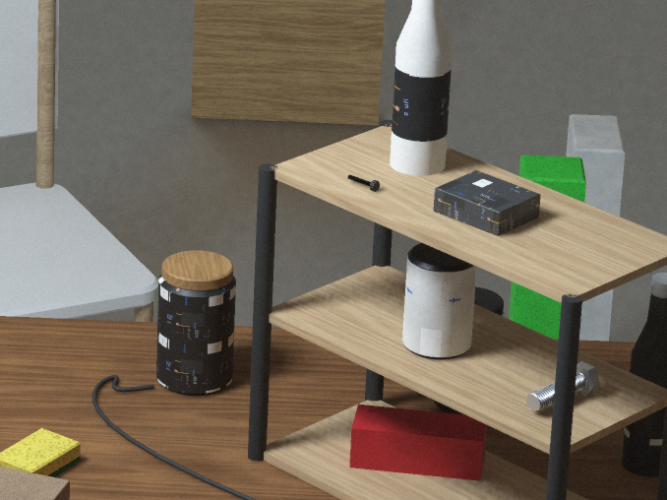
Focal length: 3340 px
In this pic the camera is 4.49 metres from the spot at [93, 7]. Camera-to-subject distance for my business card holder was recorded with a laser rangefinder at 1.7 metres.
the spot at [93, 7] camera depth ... 4.49 metres
